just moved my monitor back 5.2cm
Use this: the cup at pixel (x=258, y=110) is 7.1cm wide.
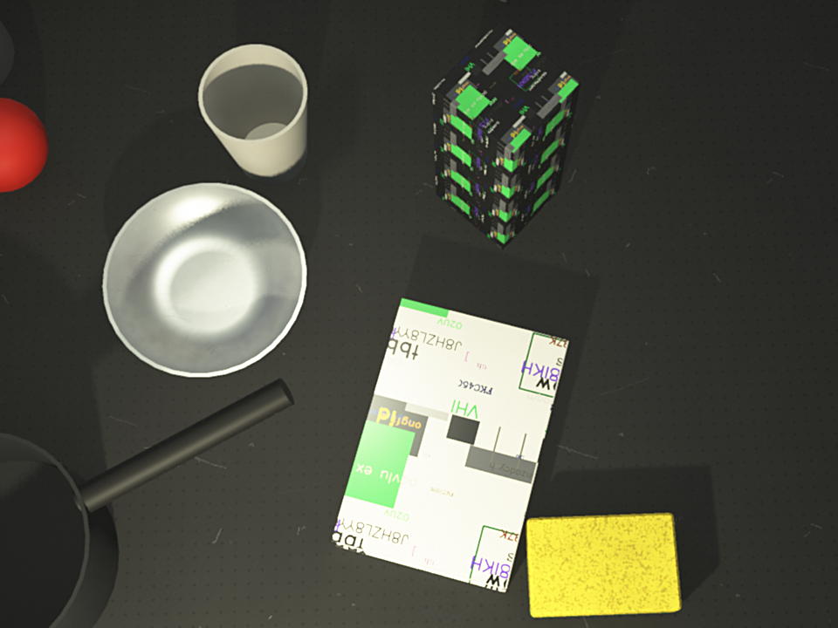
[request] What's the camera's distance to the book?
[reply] 86.8cm
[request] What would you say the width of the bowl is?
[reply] 14.1cm
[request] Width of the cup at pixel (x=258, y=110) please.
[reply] 7.1cm
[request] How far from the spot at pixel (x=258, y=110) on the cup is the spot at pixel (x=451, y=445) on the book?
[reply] 28.5cm
